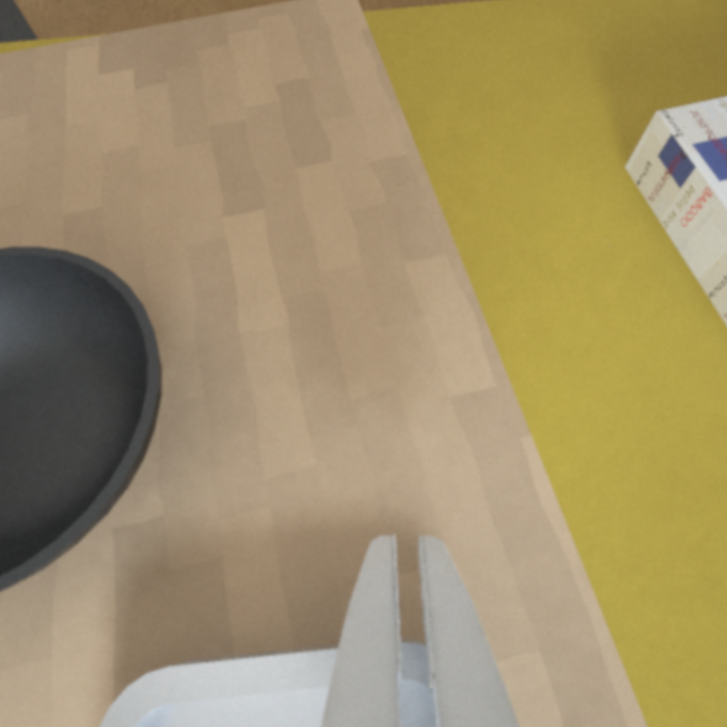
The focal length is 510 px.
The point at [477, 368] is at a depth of 163 millimeters.
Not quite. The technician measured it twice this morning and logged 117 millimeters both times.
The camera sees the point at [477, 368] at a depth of 117 millimeters.
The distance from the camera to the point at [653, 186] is 132 millimeters.
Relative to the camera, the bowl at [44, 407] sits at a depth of 114 millimeters.
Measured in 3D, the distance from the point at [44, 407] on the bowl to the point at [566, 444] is 116 millimeters.
